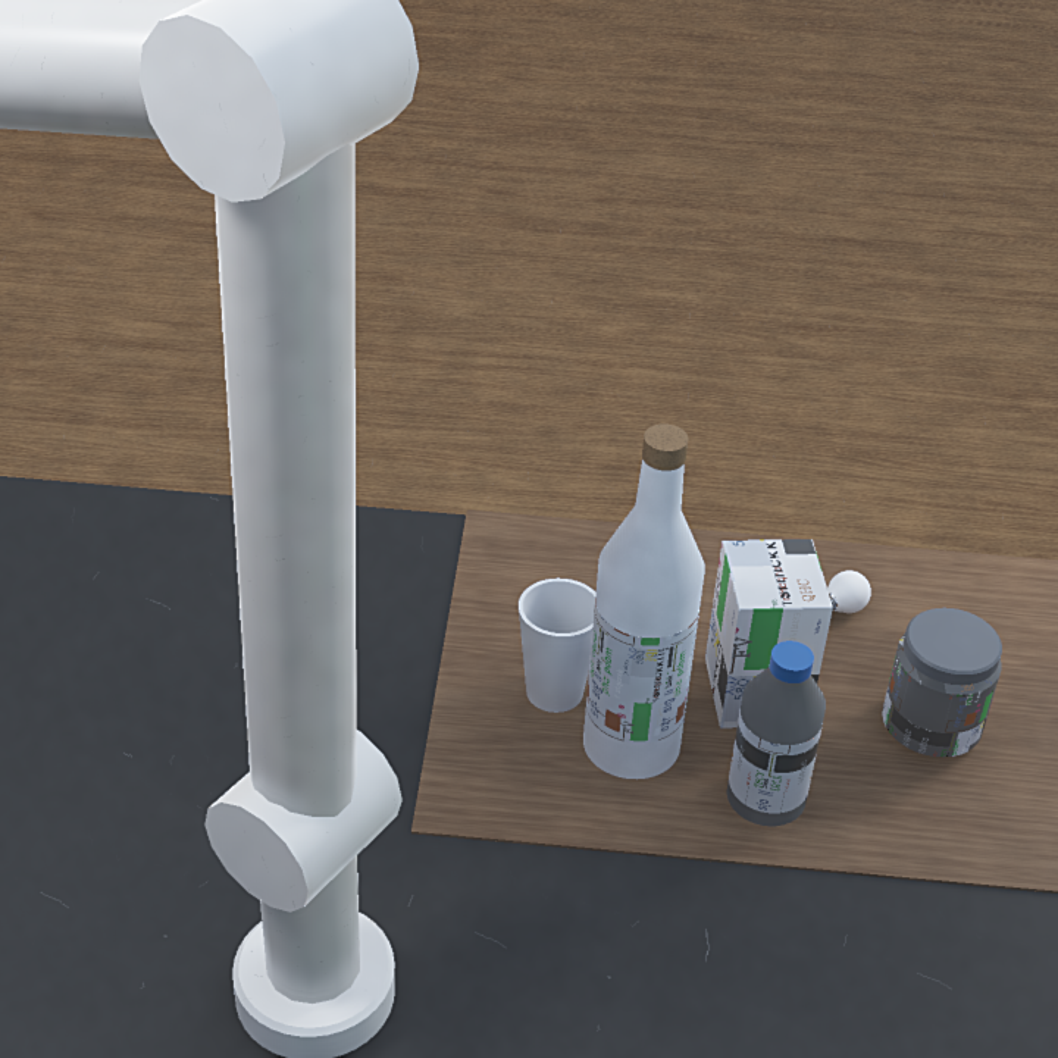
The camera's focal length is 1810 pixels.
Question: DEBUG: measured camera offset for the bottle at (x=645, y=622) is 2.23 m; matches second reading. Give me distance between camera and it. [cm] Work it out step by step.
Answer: Depth: about 223.0 cm (your figure)
No estimate is needed, so the answer is 223.0 cm.
